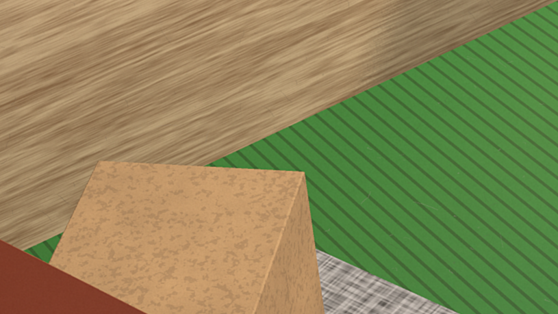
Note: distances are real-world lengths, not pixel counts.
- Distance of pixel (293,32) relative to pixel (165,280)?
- 0.536 m
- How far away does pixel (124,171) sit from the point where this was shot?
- 0.903 m
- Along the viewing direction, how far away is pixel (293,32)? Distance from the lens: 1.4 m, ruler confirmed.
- 1.4 m
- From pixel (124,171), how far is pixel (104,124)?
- 0.417 m
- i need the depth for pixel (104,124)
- 1.349 m
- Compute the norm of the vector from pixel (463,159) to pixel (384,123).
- 0.059 m
